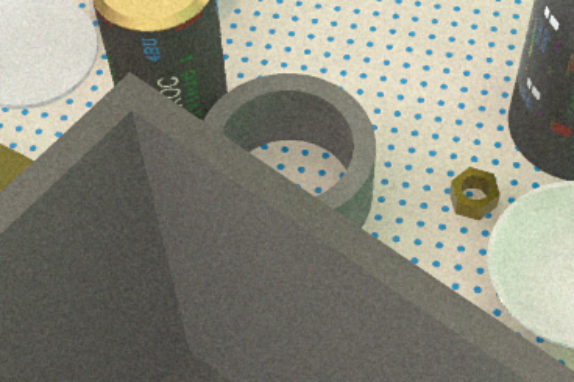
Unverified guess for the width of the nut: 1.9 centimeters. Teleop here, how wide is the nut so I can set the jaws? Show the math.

Distance ≈ 67.8 cm
Edges: (451, 187), (498, 200)
Size in pixels = sqrt((498 - 451)^2 + (200 - 187)^2) = 49 px
Focal length ≈ 1160 px
Physical size = distance * size in pixels / focal length = 67.8 * 49 / 1160 = 2.9 cm
